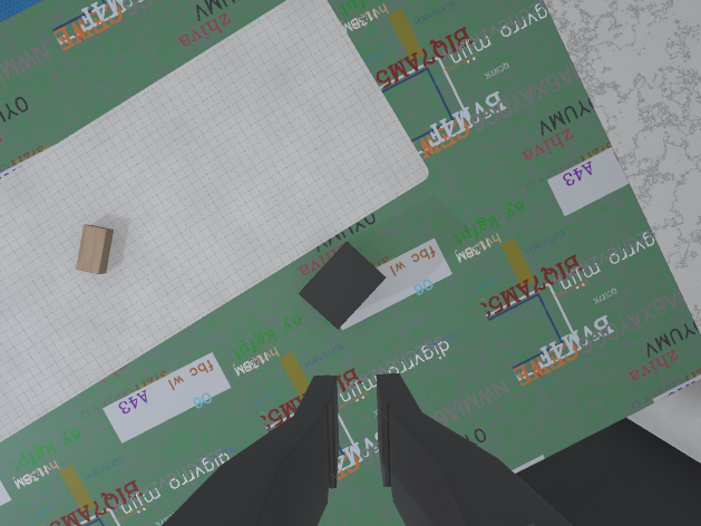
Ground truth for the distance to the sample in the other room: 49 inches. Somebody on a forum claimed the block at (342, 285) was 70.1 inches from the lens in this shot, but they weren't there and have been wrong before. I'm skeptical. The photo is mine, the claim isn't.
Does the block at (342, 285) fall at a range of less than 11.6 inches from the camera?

No

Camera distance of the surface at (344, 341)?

~17.3 inches

